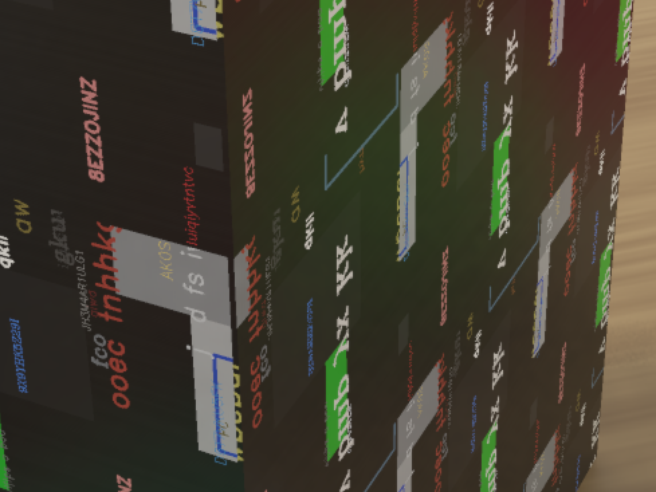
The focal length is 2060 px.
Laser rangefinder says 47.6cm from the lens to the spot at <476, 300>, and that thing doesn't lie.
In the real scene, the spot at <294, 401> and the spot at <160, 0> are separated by 9.5cm, point to point.
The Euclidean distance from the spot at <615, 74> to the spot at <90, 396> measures 21.3cm.
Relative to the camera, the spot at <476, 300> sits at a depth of 47.6cm.
